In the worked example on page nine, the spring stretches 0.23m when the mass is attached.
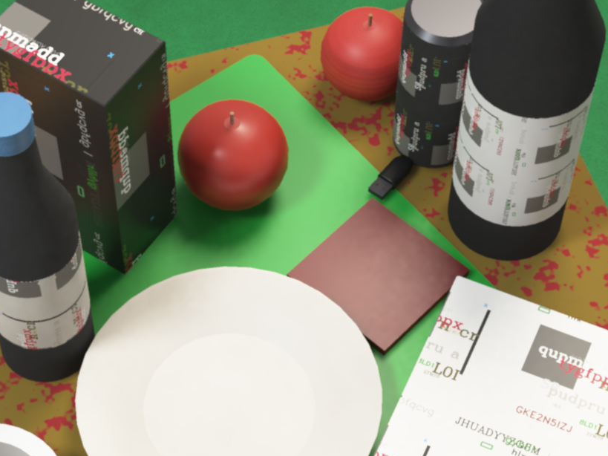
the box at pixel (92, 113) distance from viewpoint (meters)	1.013
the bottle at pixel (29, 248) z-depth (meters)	0.98
